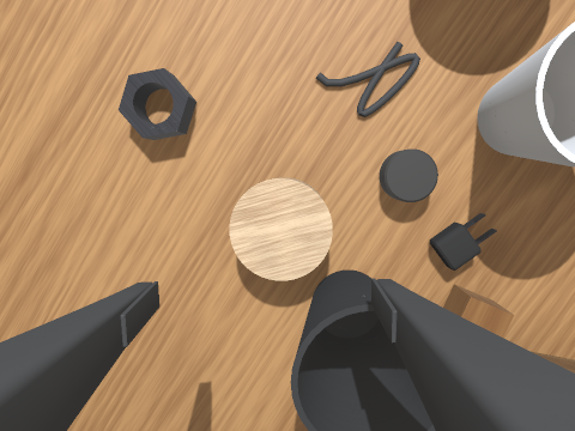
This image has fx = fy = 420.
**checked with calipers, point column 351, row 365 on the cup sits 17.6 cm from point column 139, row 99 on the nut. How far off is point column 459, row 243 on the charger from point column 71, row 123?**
22.1 cm

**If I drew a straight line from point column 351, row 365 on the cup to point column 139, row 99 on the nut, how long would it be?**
17.6 cm

